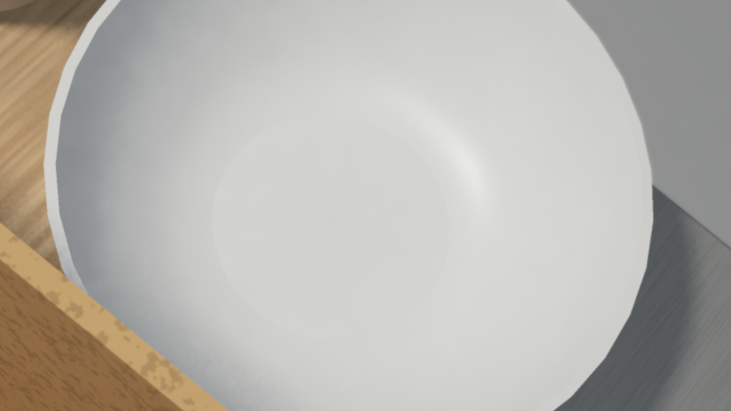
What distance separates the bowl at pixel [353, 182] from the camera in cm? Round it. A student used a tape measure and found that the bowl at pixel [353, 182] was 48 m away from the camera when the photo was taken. Roughly 48 cm. The 48 m figure must have the wrong number or unit.
